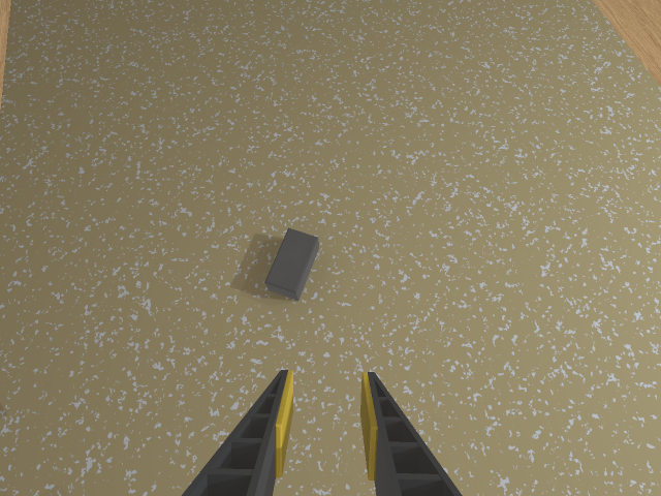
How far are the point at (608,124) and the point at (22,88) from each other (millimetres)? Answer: 642
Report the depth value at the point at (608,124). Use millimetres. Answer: 394
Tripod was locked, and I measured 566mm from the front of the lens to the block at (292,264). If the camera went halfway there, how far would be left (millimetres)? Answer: 283
